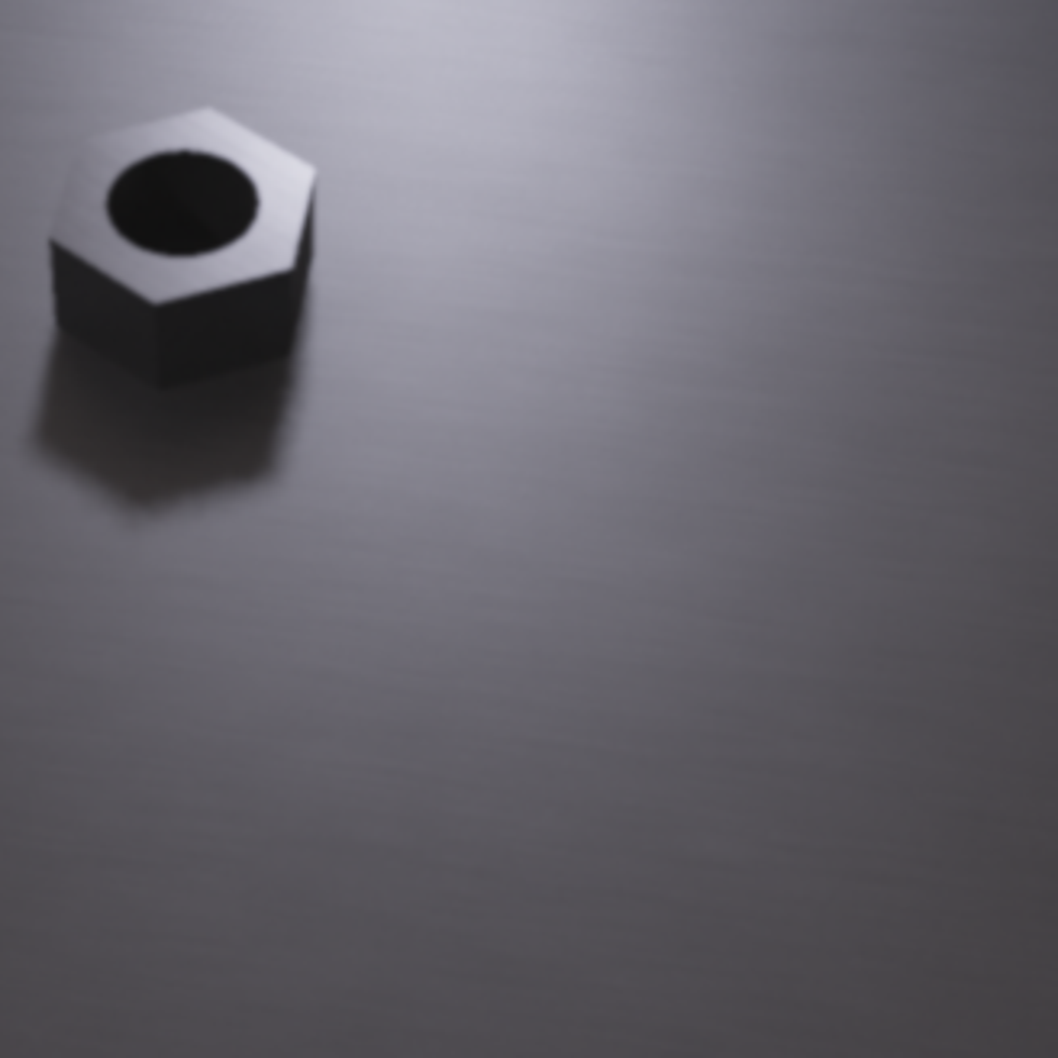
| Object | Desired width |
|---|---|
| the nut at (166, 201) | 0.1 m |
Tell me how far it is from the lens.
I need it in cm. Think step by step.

Actual size ≈ 4.1 cm
Edges: (49, 249), (311, 249)
Size in pixels = 311 - 49 = 262 px
Focal length ≈ 3260 px
Distance = focal length · actual size / size in pixels = 3260 · 4.1 / 262 = 51.0 cm
